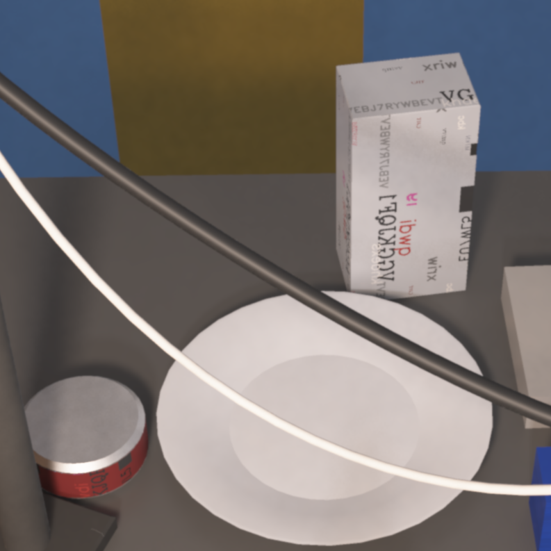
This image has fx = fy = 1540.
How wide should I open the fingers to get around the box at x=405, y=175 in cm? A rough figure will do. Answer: 10 cm.
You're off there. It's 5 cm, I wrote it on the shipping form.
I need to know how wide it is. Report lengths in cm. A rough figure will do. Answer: 5 cm.
